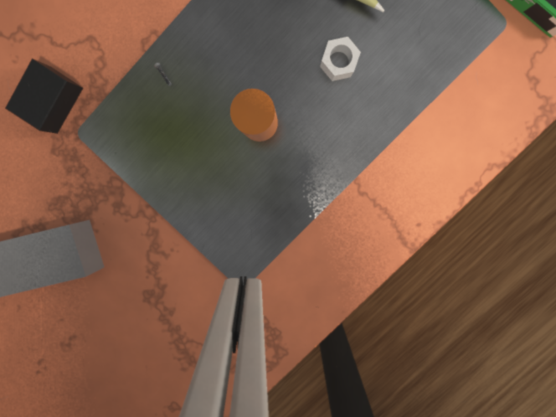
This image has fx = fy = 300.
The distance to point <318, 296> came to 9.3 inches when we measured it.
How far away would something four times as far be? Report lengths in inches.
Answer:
37.2 inches
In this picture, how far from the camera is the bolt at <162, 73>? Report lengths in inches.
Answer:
roughly 8.5 inches
